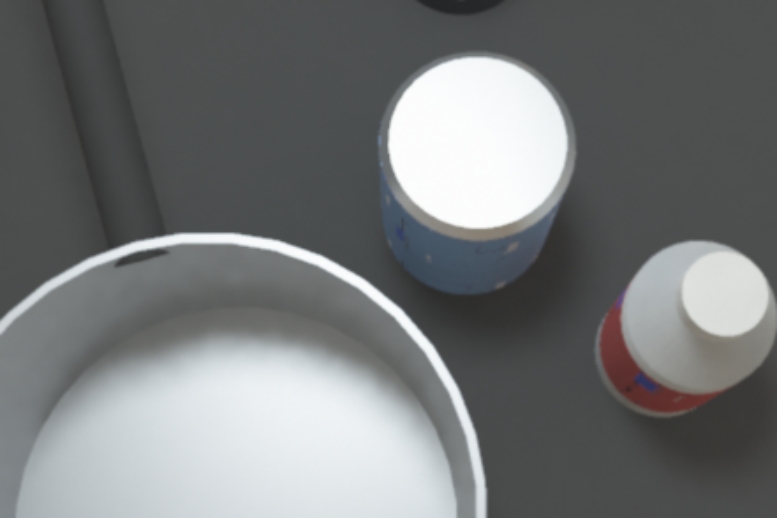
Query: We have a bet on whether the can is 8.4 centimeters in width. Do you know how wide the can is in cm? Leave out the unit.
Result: 7.1
